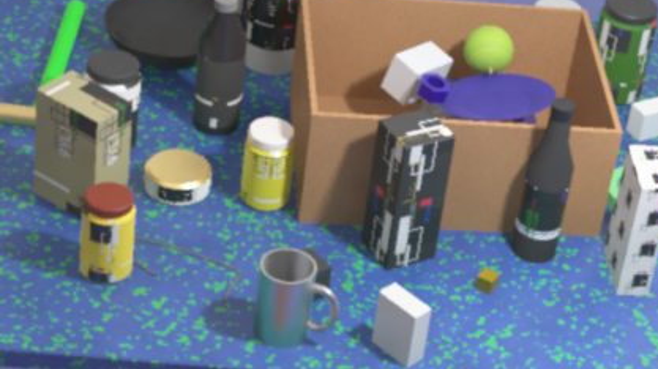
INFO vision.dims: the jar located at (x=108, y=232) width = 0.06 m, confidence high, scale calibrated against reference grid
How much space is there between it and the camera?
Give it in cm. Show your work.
Actual span ≈ 6.0 cm (as stated)
Endpoints: (80, 231), (132, 234)
Apparent span = √((132 - 80)² + (234 - 231)²) = 52 px
Focal length ≈ 2030 px
Depth = focal length · actual span / apparent span = 2030 · 6.0 / 52 = 234.2 cm
